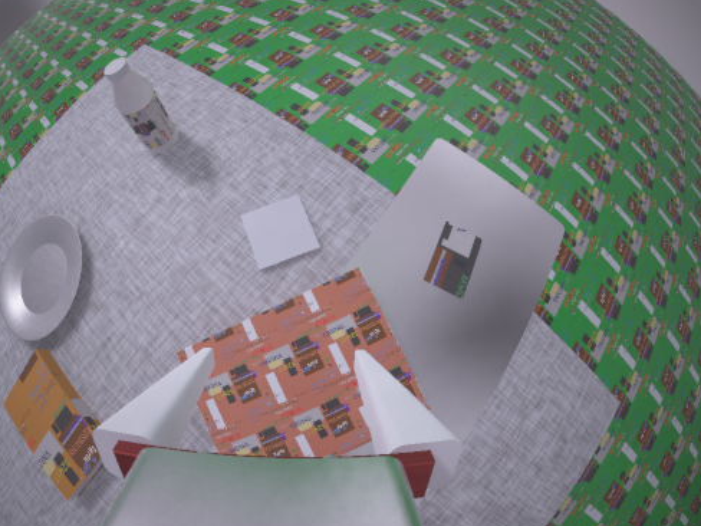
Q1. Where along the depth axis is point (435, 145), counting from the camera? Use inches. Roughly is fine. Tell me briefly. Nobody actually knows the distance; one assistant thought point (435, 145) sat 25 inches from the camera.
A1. Looks like 18 inches.

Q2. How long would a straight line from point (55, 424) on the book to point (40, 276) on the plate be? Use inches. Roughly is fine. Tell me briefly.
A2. Roughly 9 inches.

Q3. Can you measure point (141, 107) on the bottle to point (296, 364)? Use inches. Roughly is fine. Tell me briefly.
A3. Around 14 inches.

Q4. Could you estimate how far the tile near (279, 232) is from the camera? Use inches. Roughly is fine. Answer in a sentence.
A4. That's 16 inches.

